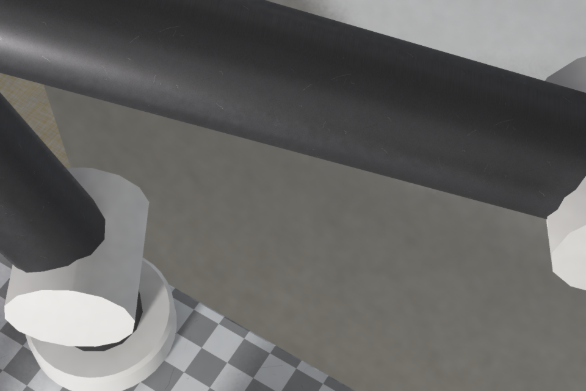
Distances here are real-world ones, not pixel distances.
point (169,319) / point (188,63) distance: 0.437 m
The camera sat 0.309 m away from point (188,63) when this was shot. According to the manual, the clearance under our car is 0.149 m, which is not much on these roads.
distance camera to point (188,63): 0.309 m
